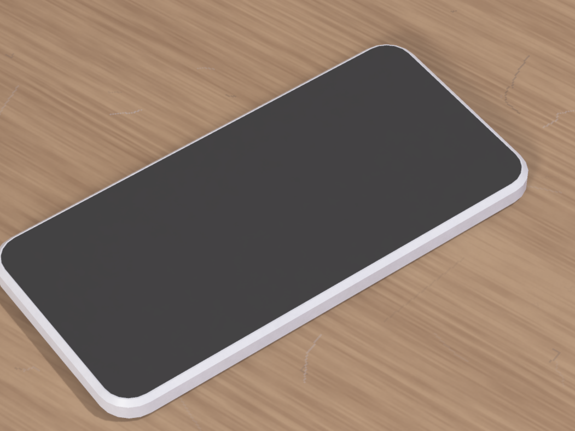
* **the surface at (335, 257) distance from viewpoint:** 664 mm
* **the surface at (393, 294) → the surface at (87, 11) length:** 148 mm
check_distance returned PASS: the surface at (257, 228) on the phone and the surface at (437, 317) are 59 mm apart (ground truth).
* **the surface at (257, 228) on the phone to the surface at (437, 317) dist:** 59 mm
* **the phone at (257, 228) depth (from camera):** 682 mm
